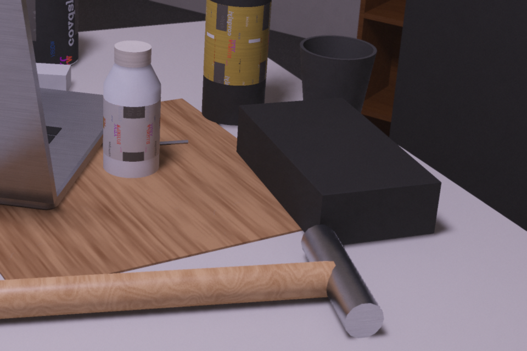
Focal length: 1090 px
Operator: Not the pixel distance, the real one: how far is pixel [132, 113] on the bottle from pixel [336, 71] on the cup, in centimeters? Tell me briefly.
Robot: About 20.6 cm apart.
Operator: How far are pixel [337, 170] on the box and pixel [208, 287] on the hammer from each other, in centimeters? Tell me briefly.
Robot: 16.8 cm
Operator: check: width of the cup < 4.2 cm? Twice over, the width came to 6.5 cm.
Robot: No.
